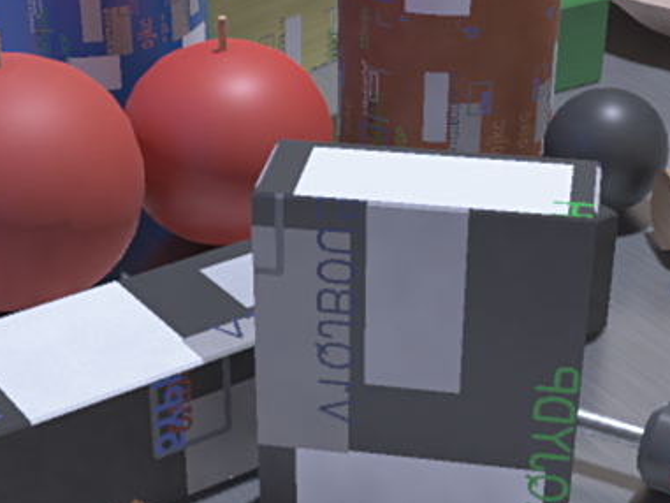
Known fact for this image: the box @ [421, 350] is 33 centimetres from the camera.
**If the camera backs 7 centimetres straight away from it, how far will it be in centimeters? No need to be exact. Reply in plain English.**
That comes to 40 centimetres.

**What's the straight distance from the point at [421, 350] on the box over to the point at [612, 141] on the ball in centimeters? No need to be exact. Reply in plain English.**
The Euclidean distance from the point at [421, 350] on the box to the point at [612, 141] on the ball measures 18 centimetres.

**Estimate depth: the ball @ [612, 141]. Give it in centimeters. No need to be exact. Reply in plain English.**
The range from the camera to the ball @ [612, 141] is 49 centimetres.

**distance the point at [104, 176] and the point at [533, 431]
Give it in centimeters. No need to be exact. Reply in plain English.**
From the point at [104, 176] to the point at [533, 431] it is 15 centimetres.

